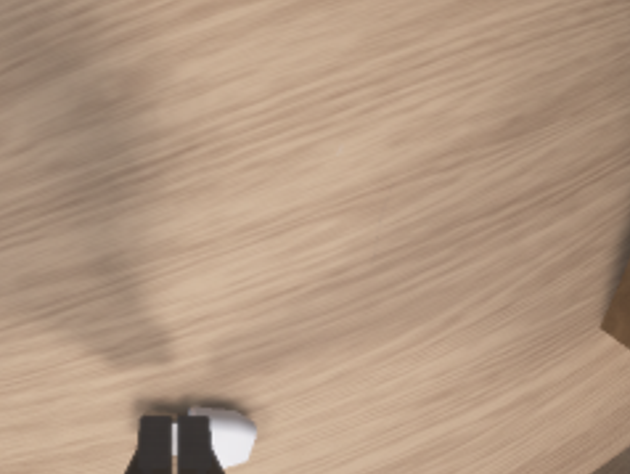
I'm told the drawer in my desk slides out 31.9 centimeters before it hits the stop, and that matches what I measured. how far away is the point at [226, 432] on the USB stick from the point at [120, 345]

About 3.6 centimeters

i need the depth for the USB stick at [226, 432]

About 13.1 centimeters

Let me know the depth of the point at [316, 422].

About 14.9 centimeters

